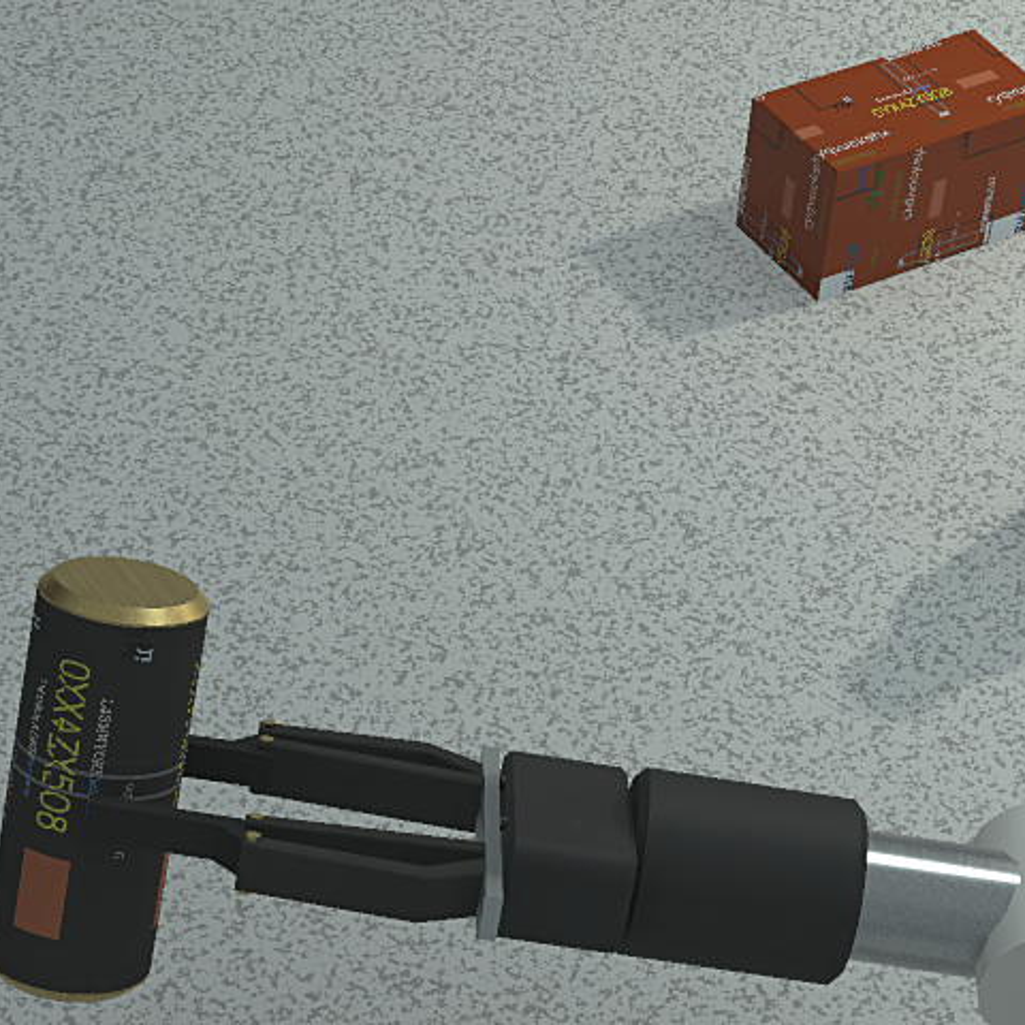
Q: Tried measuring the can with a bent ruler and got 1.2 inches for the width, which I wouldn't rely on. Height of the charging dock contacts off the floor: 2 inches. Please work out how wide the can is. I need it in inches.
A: Around 2 inches
